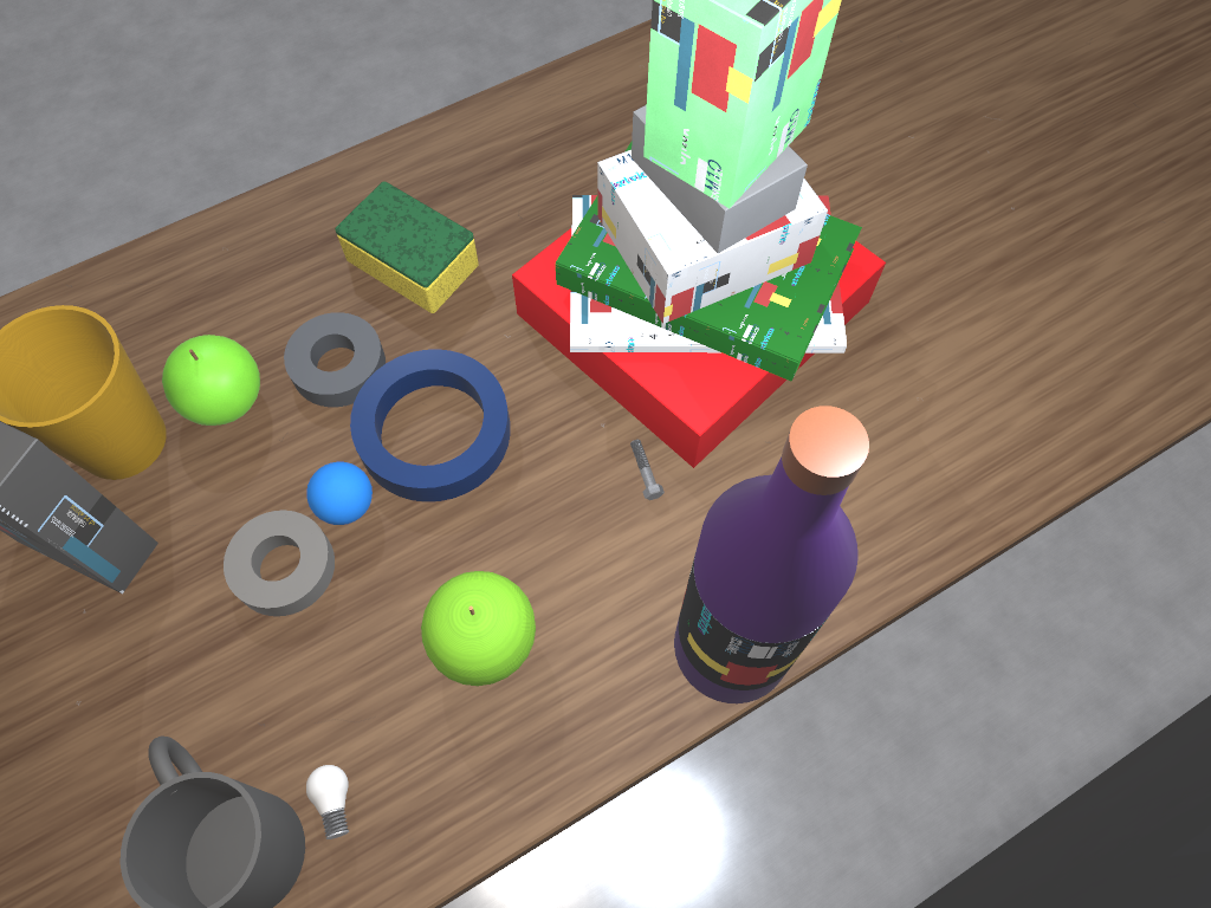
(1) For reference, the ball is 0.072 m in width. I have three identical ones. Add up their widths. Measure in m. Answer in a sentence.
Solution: Going by the figure you gave, it's 0.216 metres.
